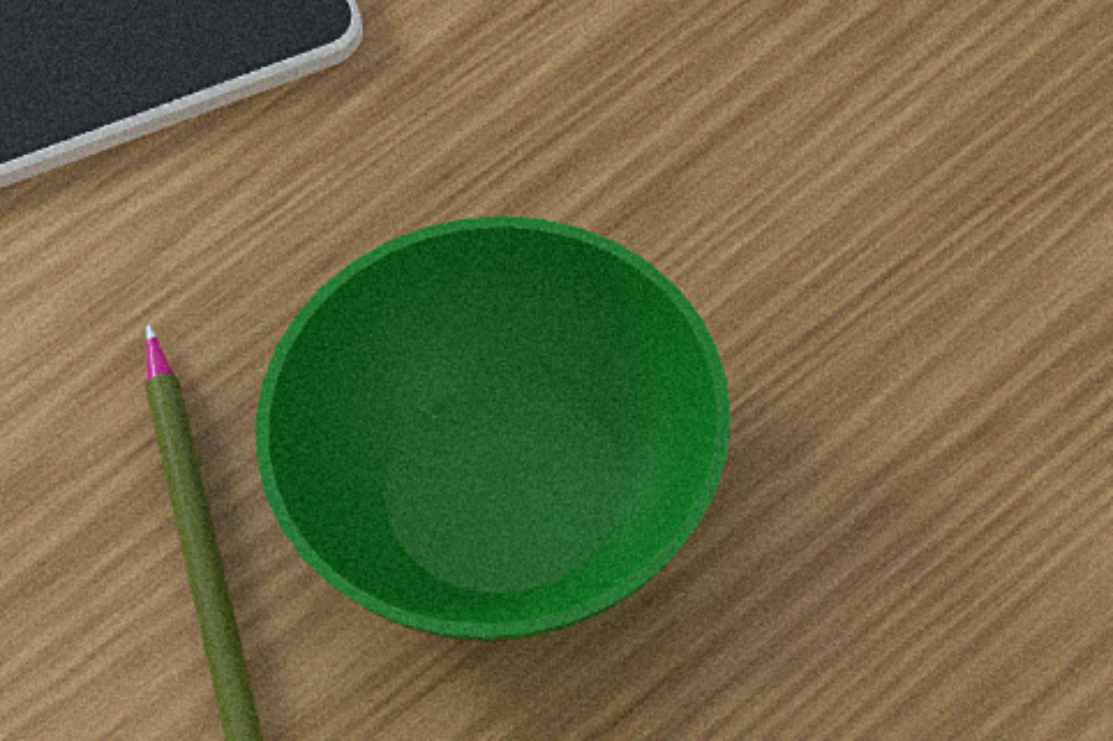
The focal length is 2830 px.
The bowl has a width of 0.104m.
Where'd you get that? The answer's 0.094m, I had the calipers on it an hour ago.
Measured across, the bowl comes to 0.094m.
